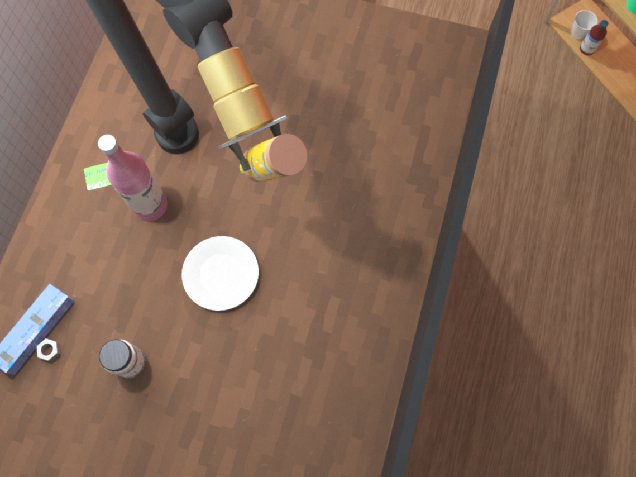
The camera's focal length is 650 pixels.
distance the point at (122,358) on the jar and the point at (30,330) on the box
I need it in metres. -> 0.228
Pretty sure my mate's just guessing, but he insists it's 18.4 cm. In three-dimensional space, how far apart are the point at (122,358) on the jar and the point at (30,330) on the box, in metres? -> 0.228
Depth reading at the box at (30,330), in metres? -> 1.285
